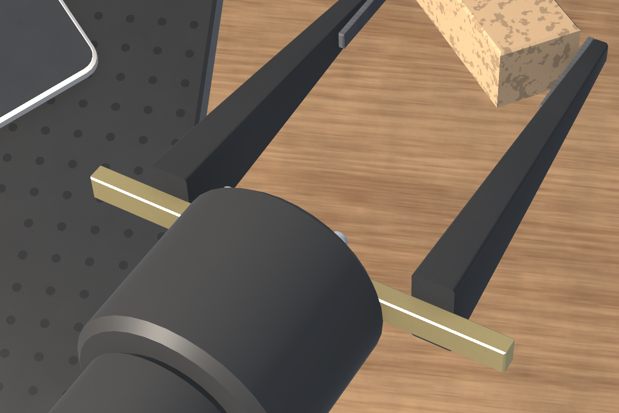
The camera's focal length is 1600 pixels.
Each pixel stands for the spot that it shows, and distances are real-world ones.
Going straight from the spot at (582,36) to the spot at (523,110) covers 0.118 m.
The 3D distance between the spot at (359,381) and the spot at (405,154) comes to 0.269 m.
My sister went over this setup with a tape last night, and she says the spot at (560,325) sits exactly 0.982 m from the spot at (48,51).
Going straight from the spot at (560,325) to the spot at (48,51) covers 0.982 m.
